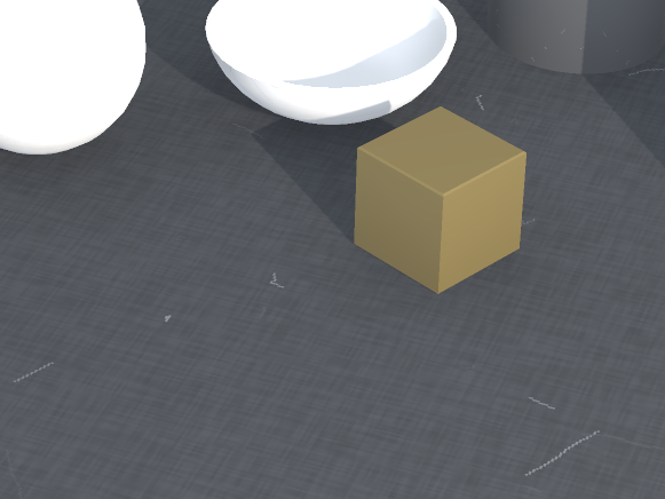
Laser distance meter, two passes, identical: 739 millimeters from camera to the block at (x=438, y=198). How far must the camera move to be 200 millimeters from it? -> 539 millimeters
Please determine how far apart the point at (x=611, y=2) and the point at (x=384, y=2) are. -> about 74 millimeters
